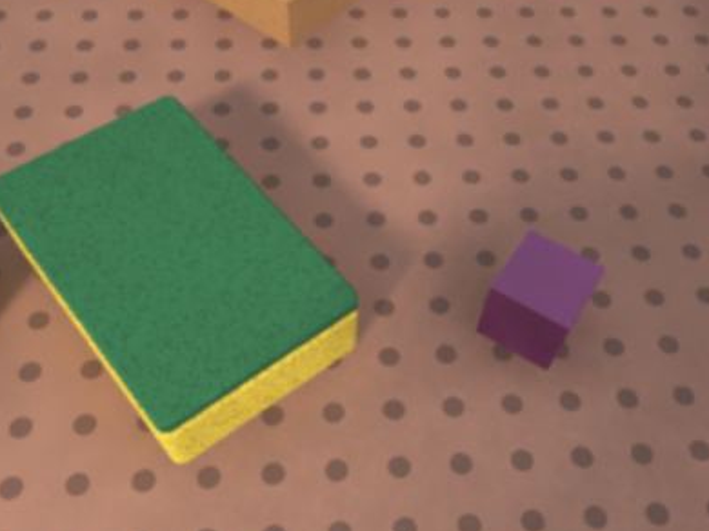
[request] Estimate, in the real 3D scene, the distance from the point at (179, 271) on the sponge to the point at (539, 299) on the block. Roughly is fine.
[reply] 4 inches
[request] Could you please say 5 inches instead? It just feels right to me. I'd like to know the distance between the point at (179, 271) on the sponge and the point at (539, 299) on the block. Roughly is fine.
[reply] 4 inches
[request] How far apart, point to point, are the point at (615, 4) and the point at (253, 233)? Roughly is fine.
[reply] 8 inches
